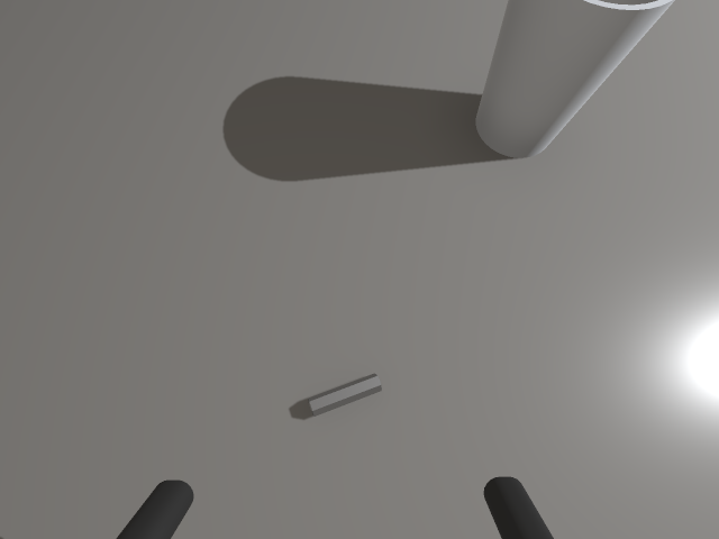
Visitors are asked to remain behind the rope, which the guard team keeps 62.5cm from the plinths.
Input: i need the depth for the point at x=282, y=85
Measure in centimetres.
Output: around 30.2cm
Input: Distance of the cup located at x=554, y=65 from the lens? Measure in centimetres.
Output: around 21.9cm
